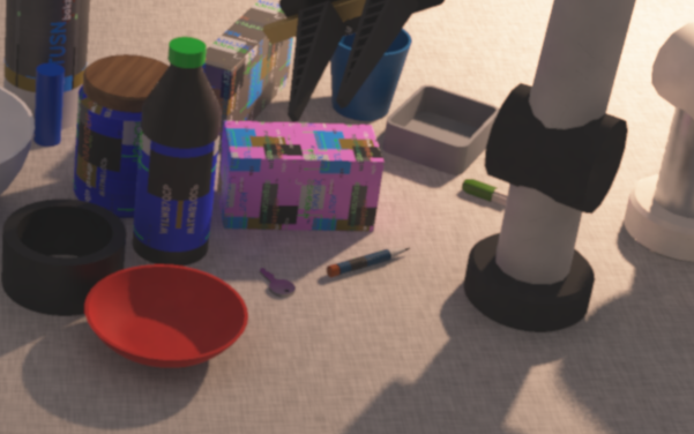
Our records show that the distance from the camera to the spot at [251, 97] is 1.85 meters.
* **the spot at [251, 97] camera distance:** 1.85 meters.
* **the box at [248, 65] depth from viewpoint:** 1.81 meters.
